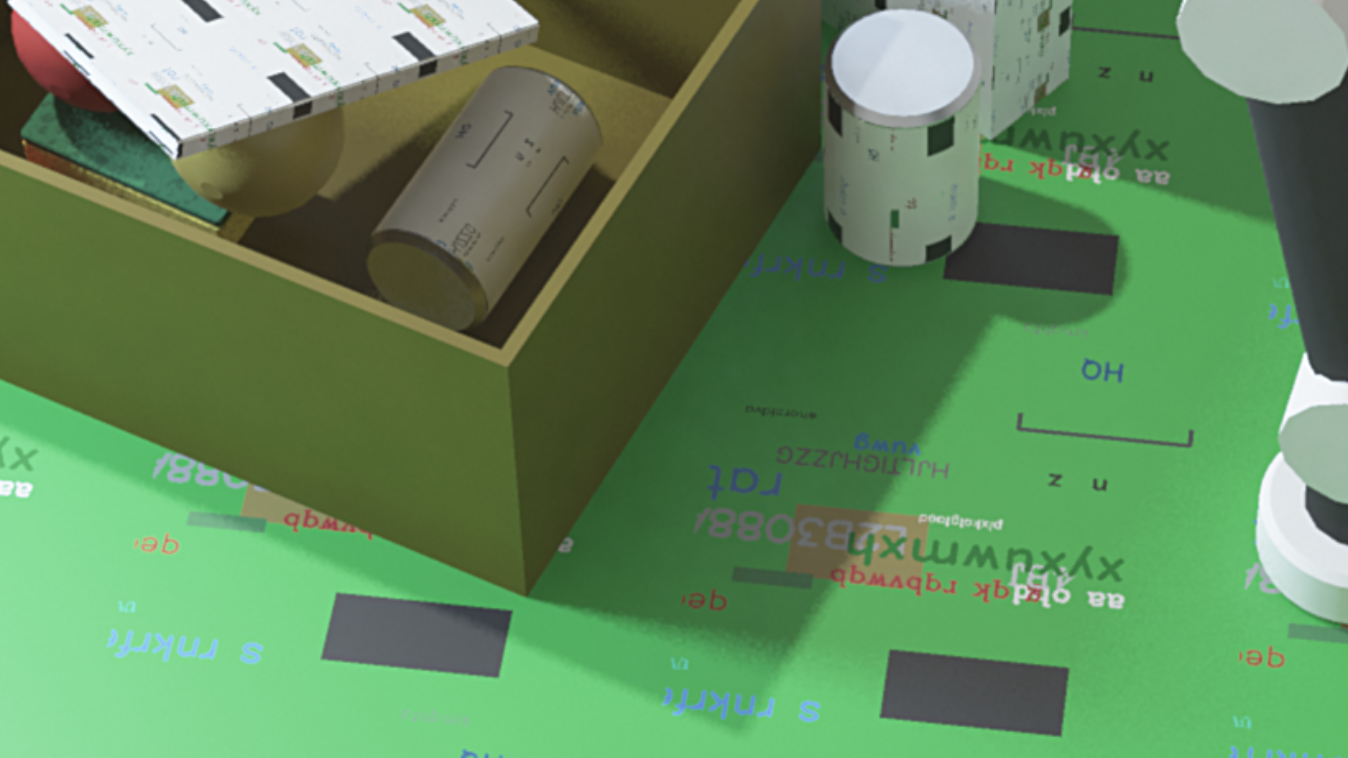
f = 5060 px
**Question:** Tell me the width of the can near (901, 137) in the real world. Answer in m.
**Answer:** Roughly 0.07 meters

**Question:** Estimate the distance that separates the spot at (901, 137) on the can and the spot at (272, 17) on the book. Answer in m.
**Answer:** Roughly 0.3 meters

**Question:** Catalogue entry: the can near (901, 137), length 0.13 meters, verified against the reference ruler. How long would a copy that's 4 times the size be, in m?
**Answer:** 0.52 meters

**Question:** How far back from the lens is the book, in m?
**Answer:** Roughly 2.42 meters

